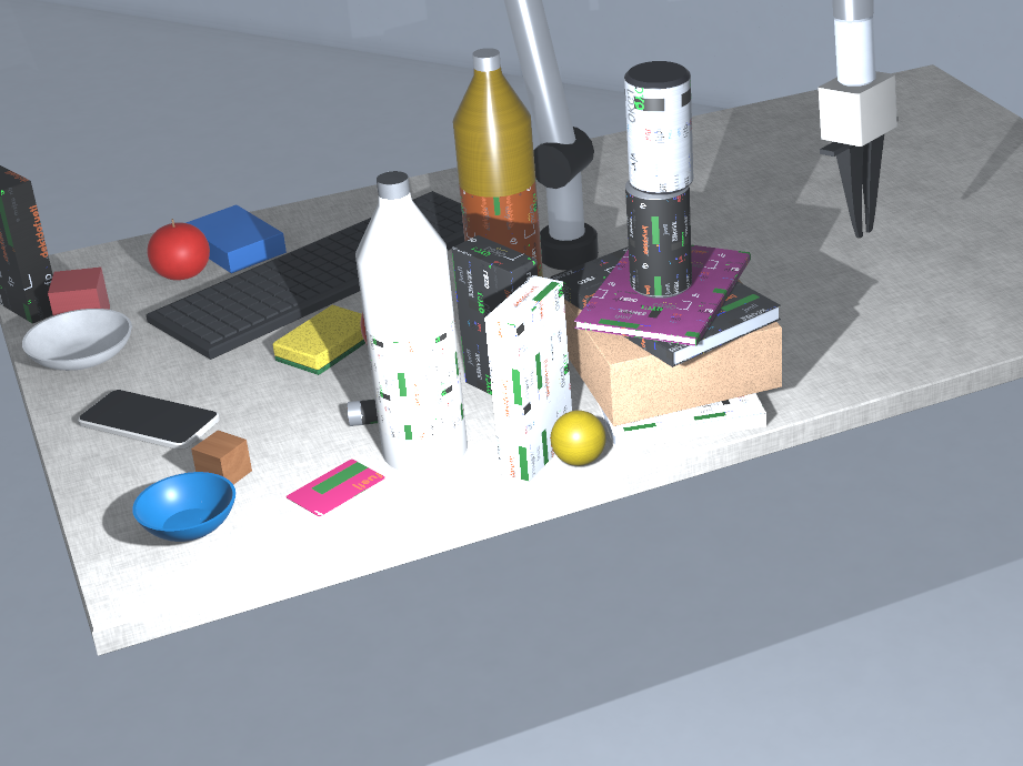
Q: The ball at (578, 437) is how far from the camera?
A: Measured from the camera, the ball at (578, 437) is 1.77 meters away.
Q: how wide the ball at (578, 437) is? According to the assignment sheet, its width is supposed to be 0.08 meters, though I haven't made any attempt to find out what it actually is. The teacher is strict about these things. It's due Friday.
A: In reality, the ball at (578, 437) is 0.05 meters wide.
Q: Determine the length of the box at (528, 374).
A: The longest visible dimension of the box at (528, 374) is 0.2 meters.
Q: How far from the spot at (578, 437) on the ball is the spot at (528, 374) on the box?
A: As the crow flies, the spot at (528, 374) on the box to the spot at (578, 437) on the ball is 0.09 meters.
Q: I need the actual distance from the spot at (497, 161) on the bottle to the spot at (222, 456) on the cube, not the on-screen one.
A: Between the spot at (497, 161) on the bottle and the spot at (222, 456) on the cube, the distance is 0.45 meters.
